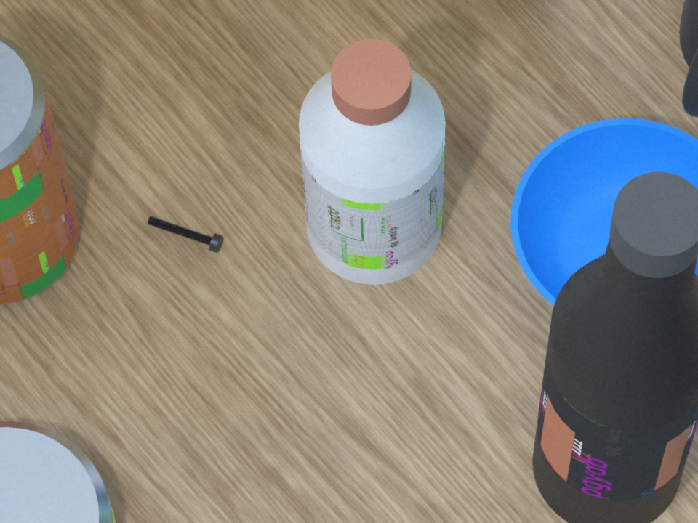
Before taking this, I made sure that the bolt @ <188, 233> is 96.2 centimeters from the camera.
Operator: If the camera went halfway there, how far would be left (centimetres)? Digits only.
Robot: 48.1
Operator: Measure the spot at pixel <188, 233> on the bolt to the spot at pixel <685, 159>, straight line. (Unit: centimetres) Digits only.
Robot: 18.7
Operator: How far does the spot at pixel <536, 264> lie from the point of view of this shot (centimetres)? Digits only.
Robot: 94.2
